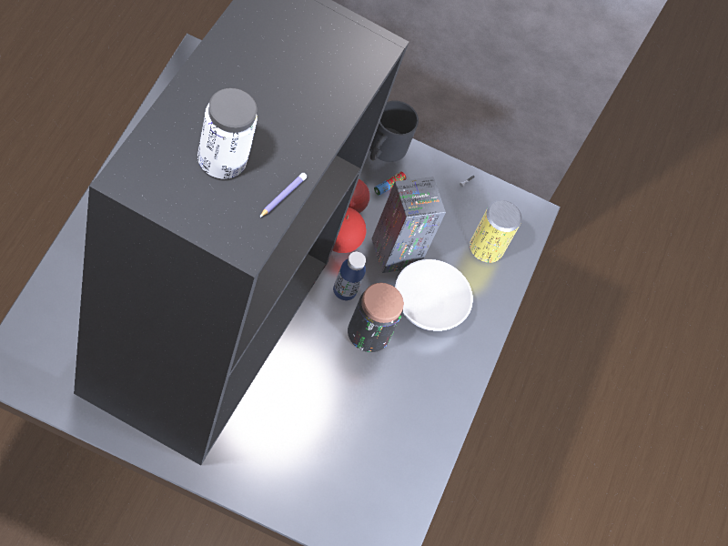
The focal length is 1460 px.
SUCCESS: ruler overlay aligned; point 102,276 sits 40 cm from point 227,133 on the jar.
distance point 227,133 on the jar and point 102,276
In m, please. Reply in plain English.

0.4 m

